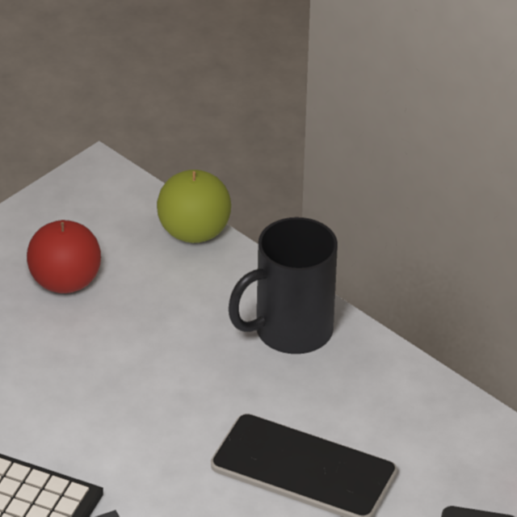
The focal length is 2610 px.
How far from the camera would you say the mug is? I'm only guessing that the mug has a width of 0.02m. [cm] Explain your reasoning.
Real size ≈ 9.2 cm
Opposite edges: (237, 282), (334, 287)
Apparent size = √((334 - 237)² + (287 - 282)²) = 97 px
Depth = focal length × real size / apparent size = 2610 × 9.2 / 97 = 247.5 cm
